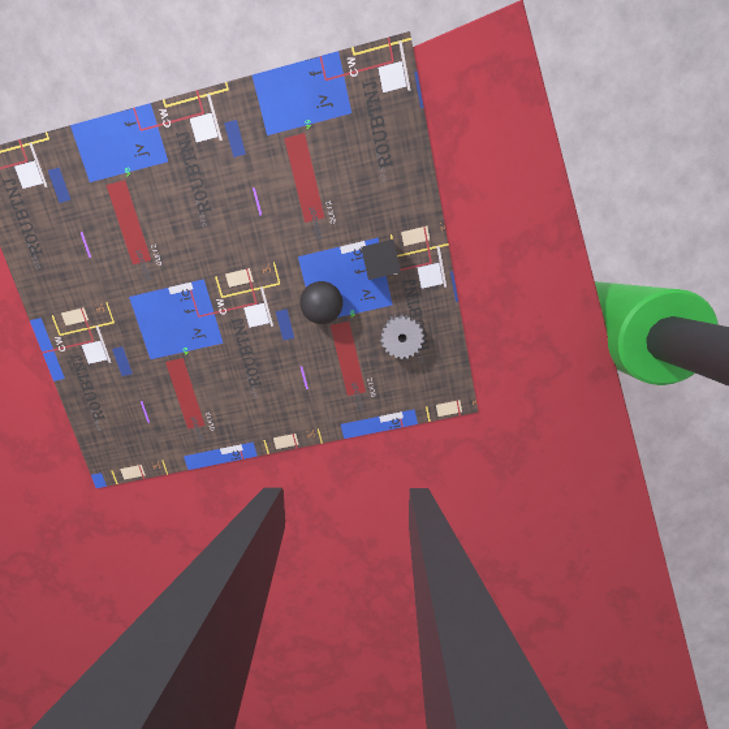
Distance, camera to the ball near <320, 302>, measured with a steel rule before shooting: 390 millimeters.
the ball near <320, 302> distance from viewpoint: 390 millimeters.
